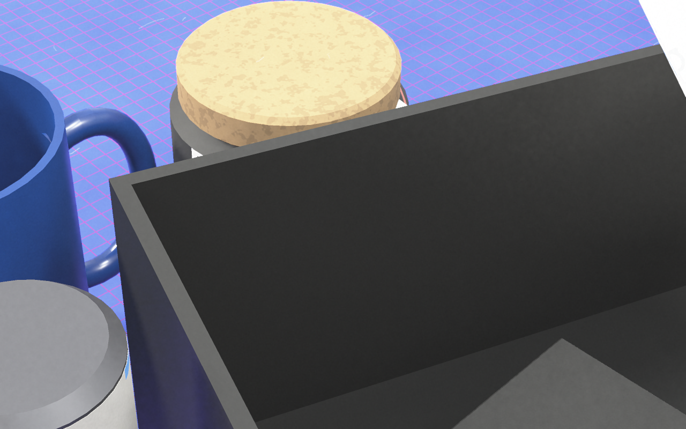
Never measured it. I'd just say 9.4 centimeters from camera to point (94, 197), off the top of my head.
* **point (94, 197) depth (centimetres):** 57
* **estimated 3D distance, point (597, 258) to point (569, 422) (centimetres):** 7.9
